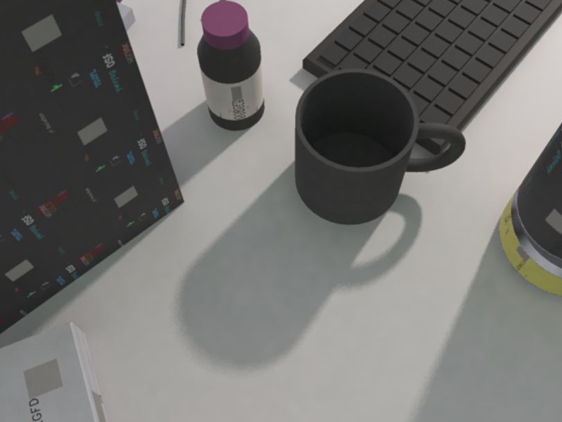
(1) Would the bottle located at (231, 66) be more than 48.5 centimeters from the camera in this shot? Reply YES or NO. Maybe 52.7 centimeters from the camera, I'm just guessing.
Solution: NO
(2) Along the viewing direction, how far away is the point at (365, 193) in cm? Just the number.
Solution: 40.8
